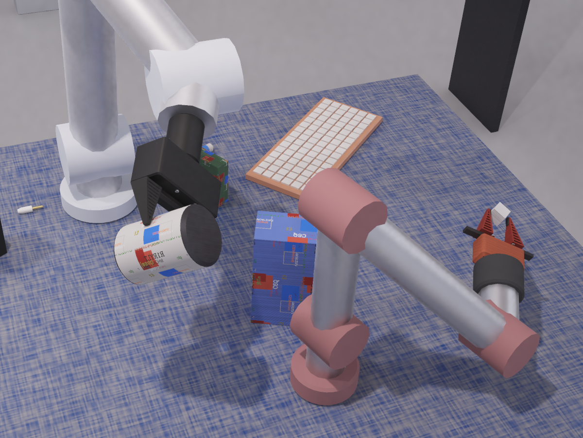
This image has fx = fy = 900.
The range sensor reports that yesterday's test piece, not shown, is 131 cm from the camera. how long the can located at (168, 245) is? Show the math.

Distance: about 105.5 cm
Edge pixels: (115, 258), (219, 230)
Span in the image = sqrt((219 - 115)^2 + (258 - 230)^2) = 108 px
Actual span = distance * span in the image / focal length = 105.5 * 108 / 900 = 12.7 cm
